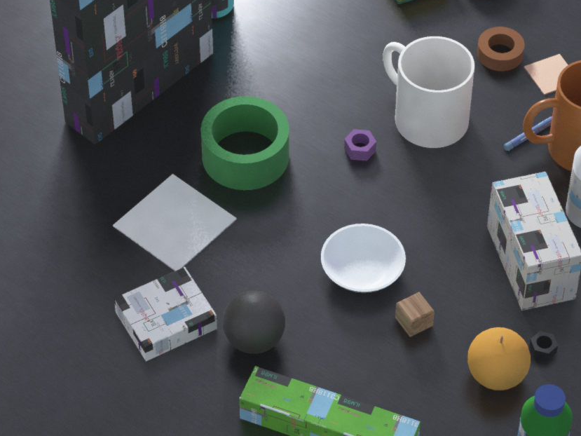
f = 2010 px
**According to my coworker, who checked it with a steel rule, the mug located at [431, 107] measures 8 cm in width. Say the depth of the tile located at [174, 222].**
201 cm

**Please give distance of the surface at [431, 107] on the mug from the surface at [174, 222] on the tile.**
28 cm

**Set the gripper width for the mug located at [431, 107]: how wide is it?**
8 cm

